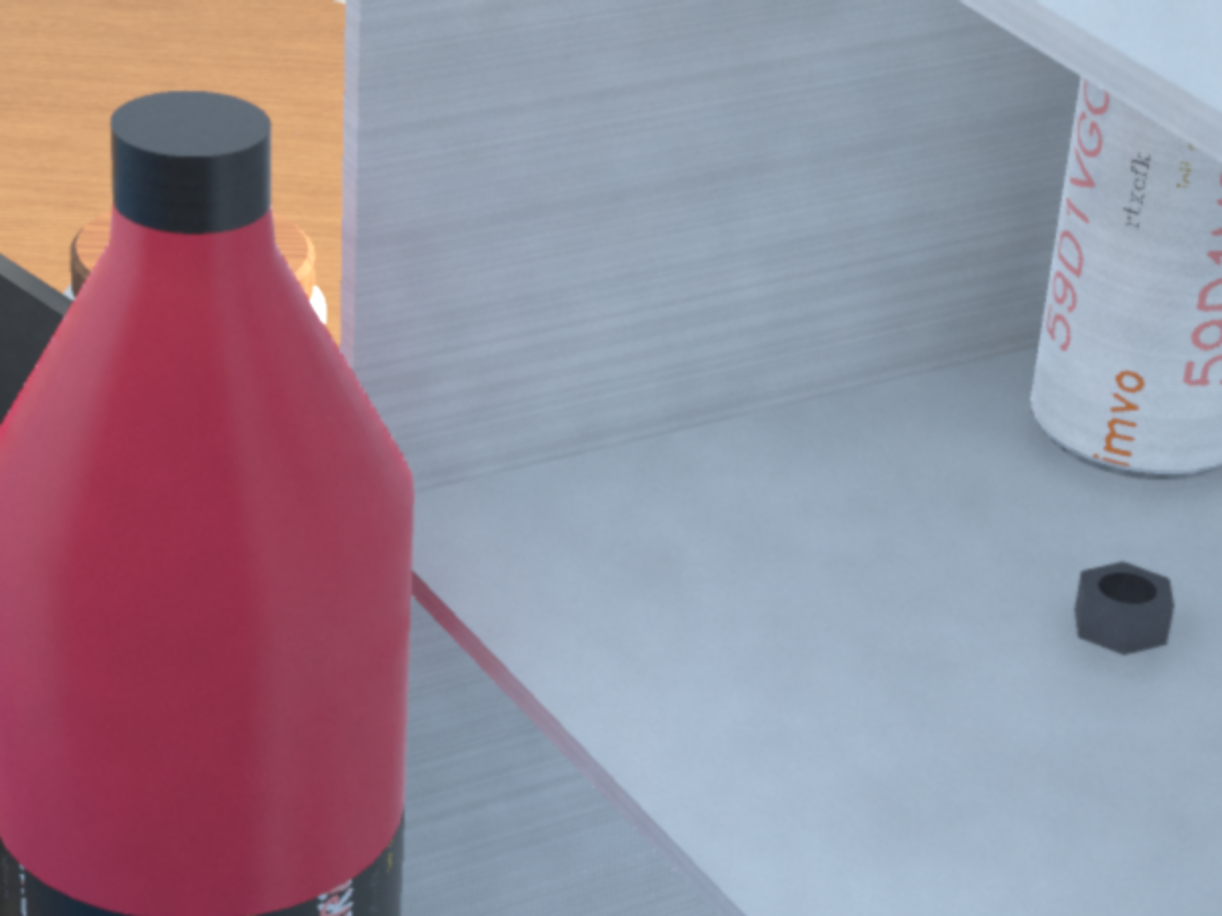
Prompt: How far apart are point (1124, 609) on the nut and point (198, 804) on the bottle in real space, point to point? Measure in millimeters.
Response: Around 197 mm.

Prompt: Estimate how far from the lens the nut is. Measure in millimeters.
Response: Around 663 mm.

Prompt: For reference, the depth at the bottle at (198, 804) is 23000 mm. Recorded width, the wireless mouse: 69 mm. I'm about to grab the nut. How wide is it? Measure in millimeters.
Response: Around 20 mm.

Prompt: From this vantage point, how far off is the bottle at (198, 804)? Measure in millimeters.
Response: About 626 mm, going by the photo. Is 23000 mm a typo?

